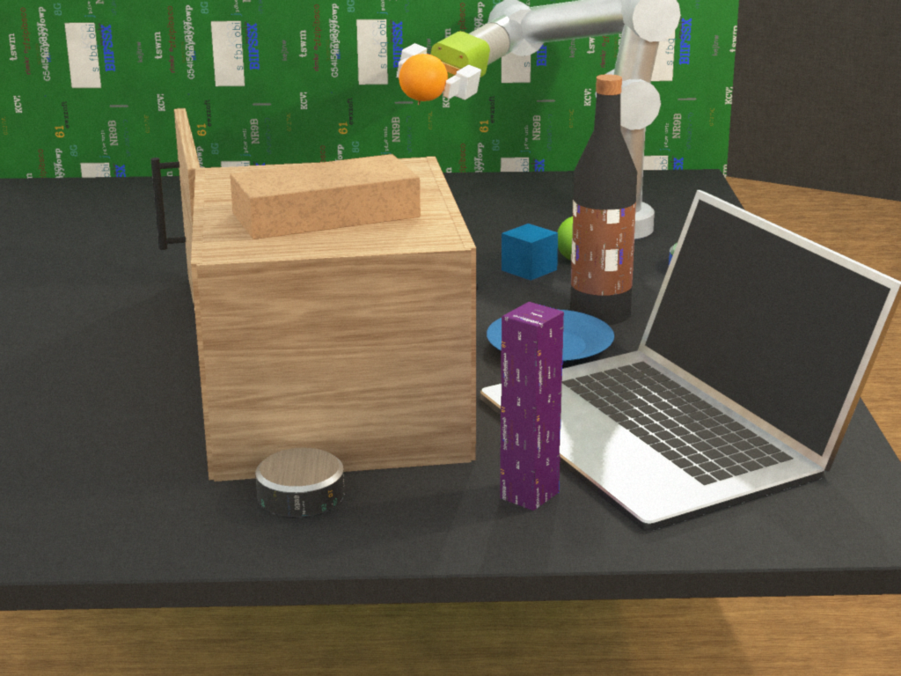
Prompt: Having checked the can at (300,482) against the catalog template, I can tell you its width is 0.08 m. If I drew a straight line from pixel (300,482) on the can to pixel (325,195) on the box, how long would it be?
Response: 0.27 m

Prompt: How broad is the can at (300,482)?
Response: 0.08 m

